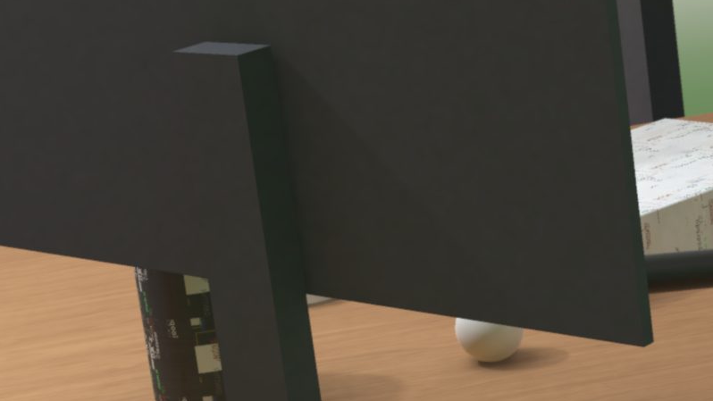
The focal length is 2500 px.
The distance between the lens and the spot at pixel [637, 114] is 12.1 ft.
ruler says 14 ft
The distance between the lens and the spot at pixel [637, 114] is 14 ft.
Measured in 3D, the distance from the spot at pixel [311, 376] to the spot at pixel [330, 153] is 0.5 ft.
